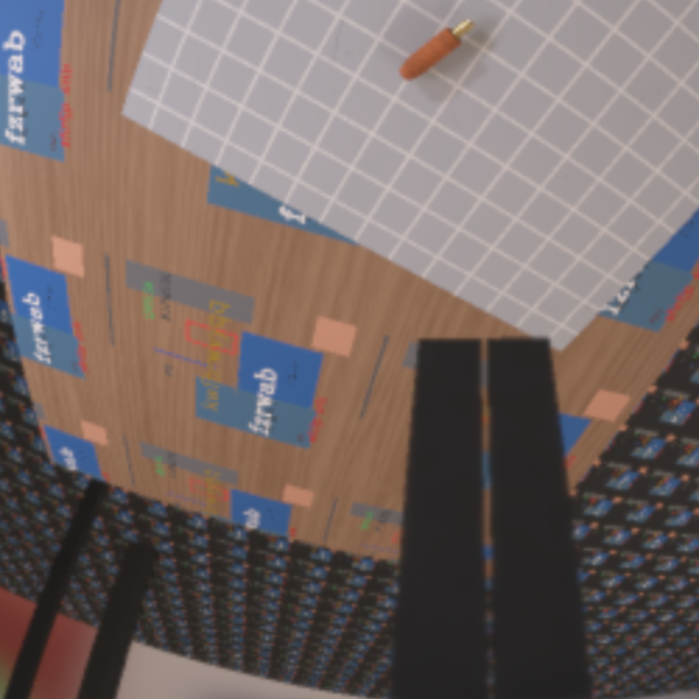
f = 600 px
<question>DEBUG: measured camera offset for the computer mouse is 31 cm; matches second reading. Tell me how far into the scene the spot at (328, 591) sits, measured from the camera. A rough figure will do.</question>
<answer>Its depth is about 269 cm.</answer>
